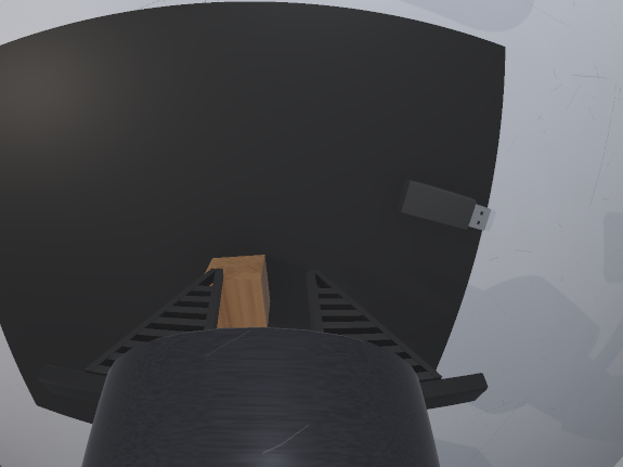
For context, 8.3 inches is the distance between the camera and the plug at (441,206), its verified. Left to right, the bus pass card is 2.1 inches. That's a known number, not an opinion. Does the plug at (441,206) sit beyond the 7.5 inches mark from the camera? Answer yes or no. Yes.
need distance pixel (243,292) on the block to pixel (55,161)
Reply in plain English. Straight line: 6.8 inches.
